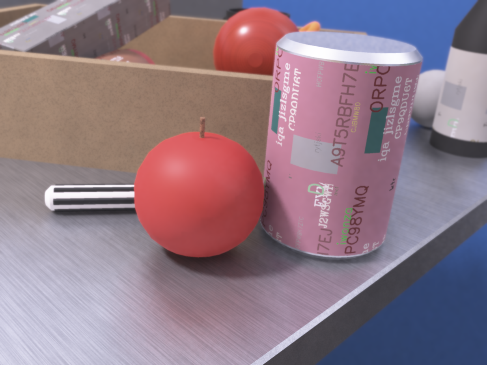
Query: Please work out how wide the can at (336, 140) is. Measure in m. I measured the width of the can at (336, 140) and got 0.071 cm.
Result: Roughly 0.071 m. The 0.071 cm figure must have the wrong number or unit.
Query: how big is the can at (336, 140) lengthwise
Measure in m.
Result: roughly 0.122 m
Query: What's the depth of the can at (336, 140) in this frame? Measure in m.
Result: roughly 0.244 m
